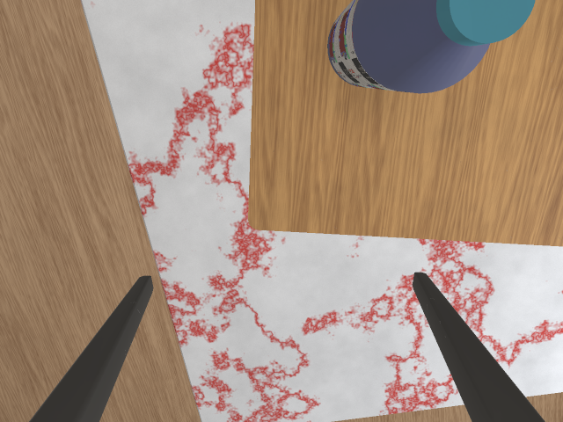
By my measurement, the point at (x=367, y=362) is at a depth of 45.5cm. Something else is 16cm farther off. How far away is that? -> 61.5cm.
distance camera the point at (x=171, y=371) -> Around 132cm.
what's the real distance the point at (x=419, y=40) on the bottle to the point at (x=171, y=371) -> Around 135.3cm.
